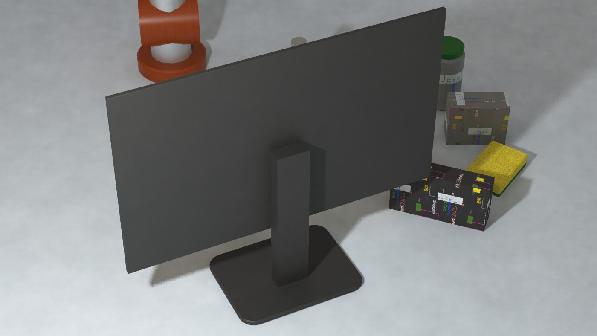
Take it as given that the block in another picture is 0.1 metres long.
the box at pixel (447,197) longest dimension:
0.15 metres
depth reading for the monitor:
1.77 metres
